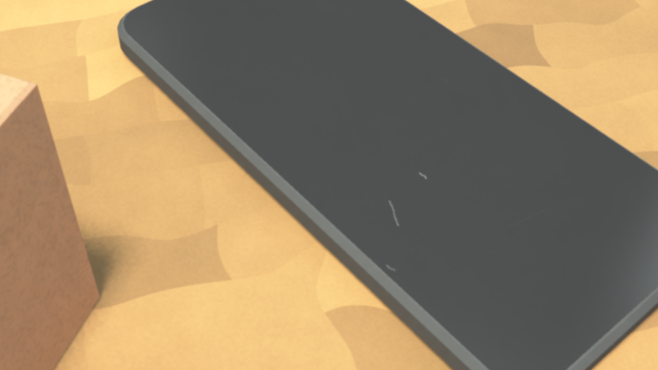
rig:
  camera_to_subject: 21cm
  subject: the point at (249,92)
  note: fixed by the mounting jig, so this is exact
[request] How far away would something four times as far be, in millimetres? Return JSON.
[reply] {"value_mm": 840}
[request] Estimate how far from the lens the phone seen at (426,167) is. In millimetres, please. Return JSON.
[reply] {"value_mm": 196}
